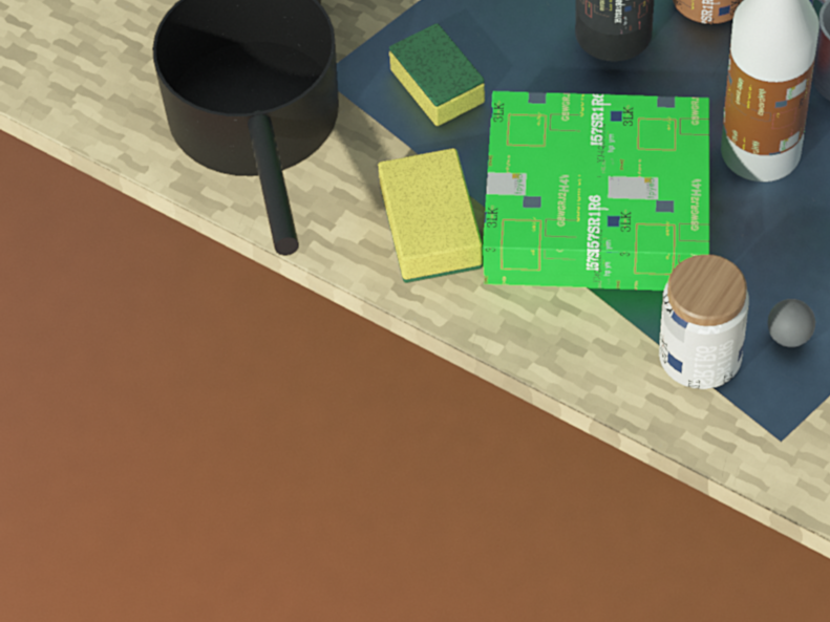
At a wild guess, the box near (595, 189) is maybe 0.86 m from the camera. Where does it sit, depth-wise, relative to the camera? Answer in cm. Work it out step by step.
Physical size ≈ 20.1 cm
Edges: (487, 187), (709, 194)
Size in pixels = √((709 − 487)² + (194 − 187)²) = 222 px
Focal length ≈ 2540 px
Depth = focal length × physical size ÷ size in pixels = 2540 × 20.1 ÷ 222 = 230.0 cm
